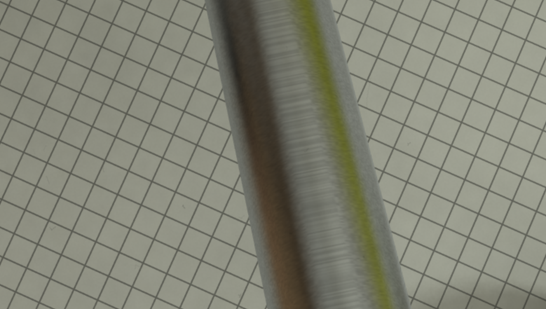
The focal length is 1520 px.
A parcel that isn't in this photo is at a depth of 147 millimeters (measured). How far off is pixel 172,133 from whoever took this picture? 647 millimeters
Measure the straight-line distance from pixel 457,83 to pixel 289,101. 210 millimeters
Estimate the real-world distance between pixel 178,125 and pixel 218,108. 18 millimeters
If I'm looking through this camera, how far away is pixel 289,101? 454 millimeters
